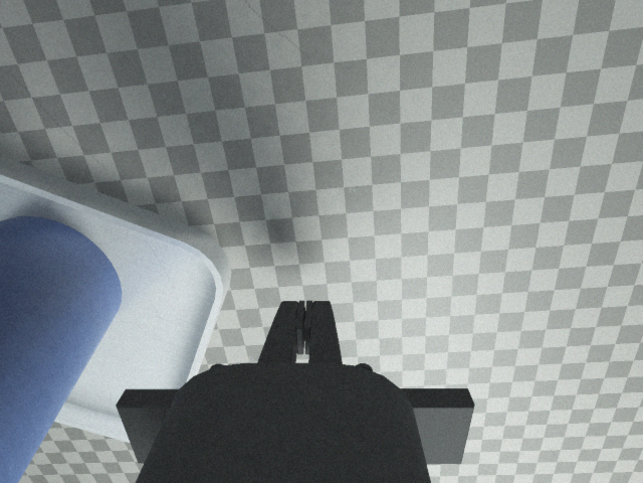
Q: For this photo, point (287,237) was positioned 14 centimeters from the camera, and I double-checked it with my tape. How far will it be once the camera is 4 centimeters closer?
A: It works out to 10 centimeters.
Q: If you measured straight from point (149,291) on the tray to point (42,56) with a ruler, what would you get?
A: 9 centimeters
